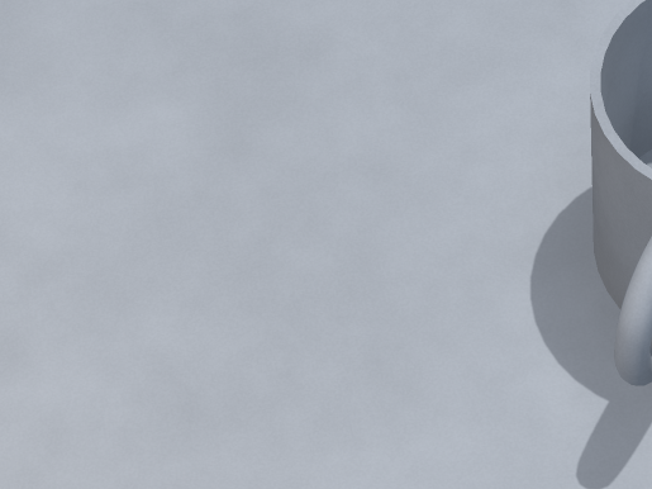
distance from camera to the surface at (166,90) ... 108 cm.
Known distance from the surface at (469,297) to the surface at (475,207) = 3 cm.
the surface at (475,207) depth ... 98 cm.
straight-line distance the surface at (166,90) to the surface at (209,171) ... 3 cm.
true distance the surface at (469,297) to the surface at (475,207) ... 3 cm.
